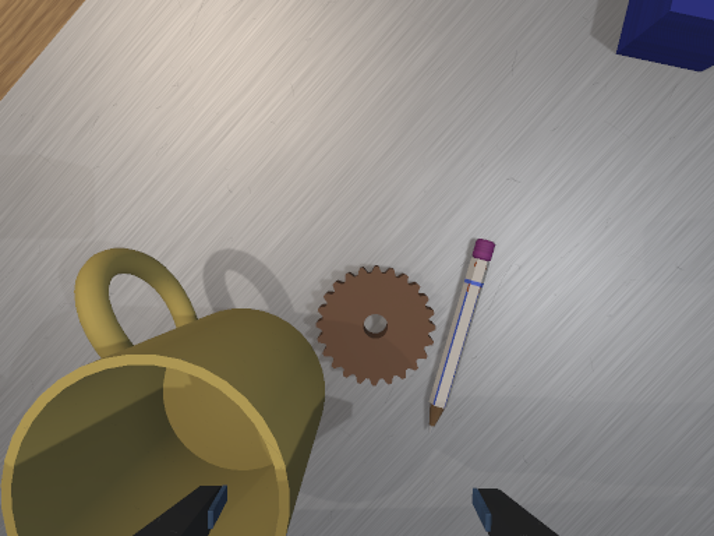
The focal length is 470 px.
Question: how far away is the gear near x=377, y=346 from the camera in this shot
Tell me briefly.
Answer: About 8.6 inches.

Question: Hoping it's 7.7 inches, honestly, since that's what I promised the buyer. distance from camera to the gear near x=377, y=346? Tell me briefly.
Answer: I'd say 8.6 inches.

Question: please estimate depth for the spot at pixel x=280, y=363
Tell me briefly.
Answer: Looks like 7 inches.

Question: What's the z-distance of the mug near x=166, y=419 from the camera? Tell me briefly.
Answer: Maybe 9.2 inches.

